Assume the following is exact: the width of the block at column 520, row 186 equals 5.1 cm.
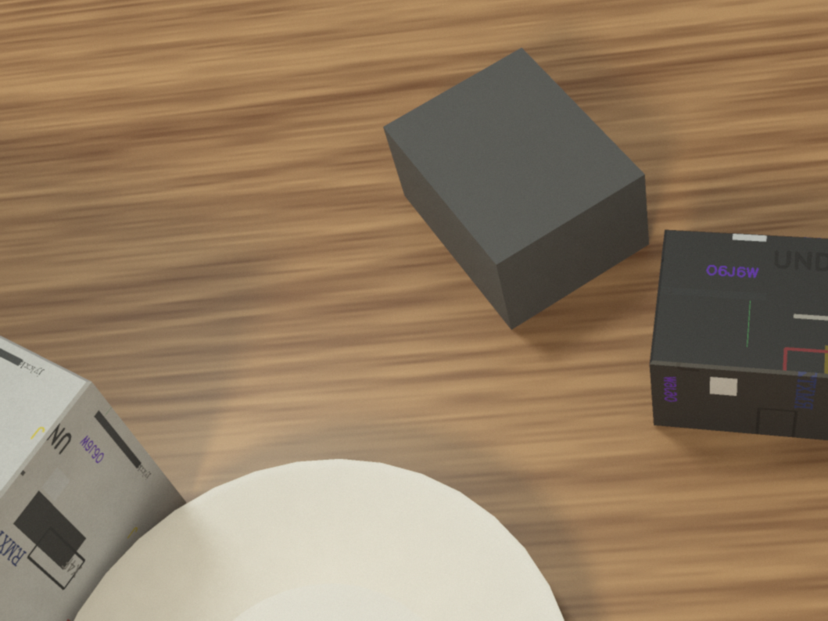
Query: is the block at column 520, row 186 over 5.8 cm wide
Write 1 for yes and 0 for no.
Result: 0
